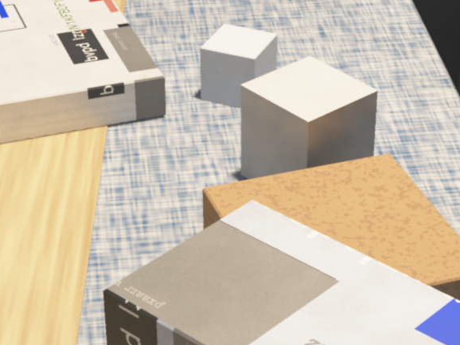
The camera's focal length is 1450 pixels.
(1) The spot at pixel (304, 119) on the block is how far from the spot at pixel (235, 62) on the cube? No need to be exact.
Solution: about 9 centimetres
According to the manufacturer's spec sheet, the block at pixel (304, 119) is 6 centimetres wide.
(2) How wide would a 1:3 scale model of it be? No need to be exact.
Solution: 2 centimetres
